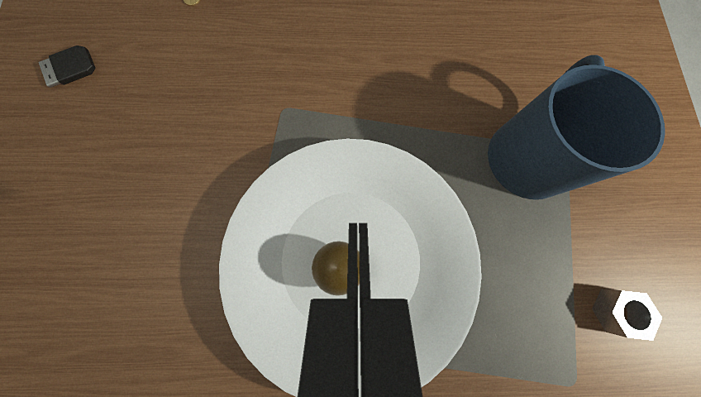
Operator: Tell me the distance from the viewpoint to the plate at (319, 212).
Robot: The camera is 26.7 centimetres from the plate at (319, 212).
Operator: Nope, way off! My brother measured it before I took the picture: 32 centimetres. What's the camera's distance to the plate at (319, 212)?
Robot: 32 centimetres, going by the figure you gave.
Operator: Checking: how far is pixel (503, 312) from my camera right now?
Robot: That's 30.8 centimetres.
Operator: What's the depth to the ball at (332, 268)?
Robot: It's 25.5 centimetres away.
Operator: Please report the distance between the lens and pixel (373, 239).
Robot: The camera is 31.6 centimetres from pixel (373, 239).
